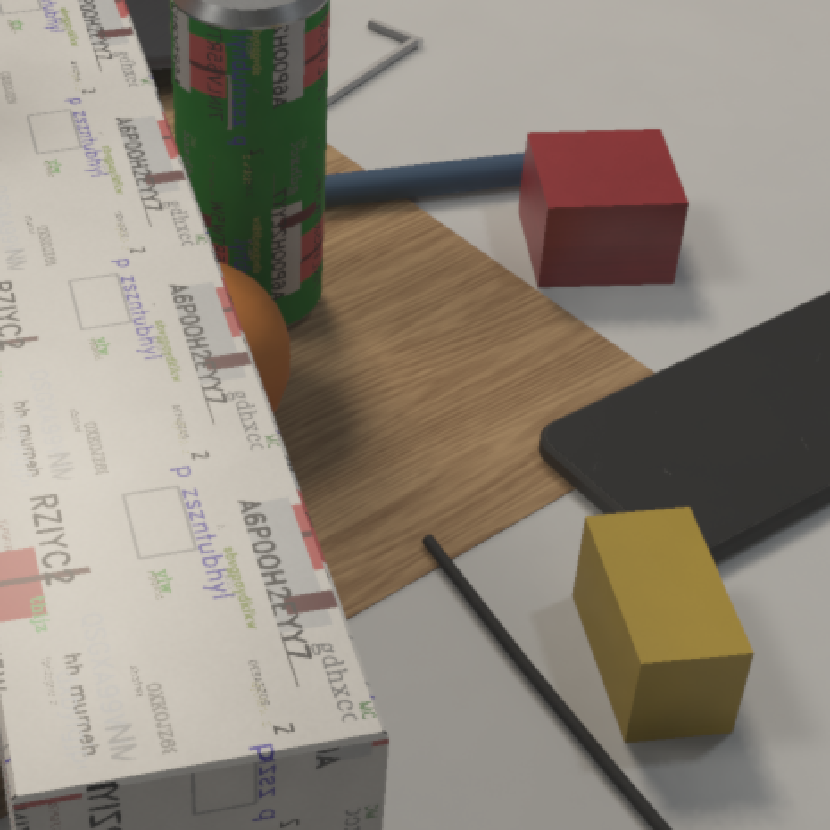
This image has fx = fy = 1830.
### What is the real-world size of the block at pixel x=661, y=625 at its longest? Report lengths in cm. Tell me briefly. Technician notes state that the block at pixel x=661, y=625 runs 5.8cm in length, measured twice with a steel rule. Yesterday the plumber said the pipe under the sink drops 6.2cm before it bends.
5.8 cm, going by the figure you gave.

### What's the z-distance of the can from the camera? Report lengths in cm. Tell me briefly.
The camera is 51.7 cm from the can.

